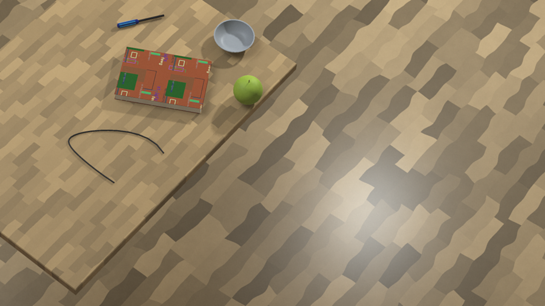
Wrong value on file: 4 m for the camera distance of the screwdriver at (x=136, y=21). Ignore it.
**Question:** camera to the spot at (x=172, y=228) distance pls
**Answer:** Around 4.37 m.

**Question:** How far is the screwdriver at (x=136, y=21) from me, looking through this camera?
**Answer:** Around 3.74 m.

